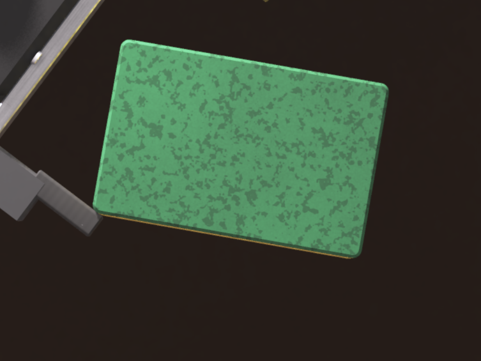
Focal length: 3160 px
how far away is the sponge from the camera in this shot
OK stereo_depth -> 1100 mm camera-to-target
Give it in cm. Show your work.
Distance from the camera = 110.0 cm (from the question)
So the depth is 110.0 cm.
